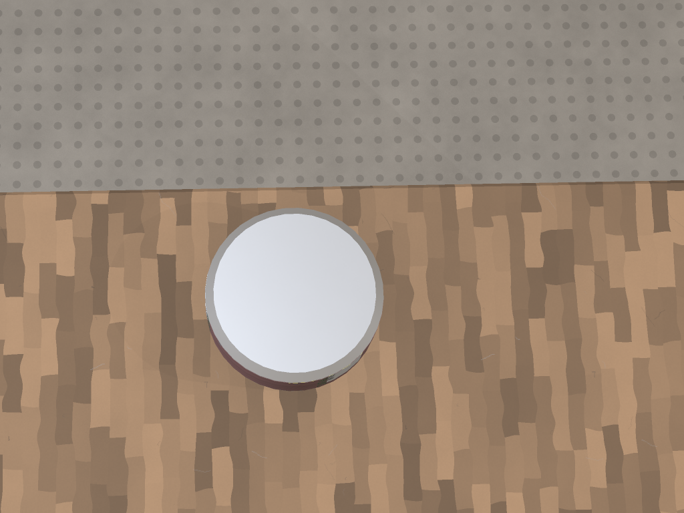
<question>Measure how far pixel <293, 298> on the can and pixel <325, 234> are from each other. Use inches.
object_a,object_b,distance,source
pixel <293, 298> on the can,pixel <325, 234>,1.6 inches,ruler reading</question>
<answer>1.6 inches</answer>
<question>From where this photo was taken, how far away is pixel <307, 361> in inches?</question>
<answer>34.4 inches</answer>
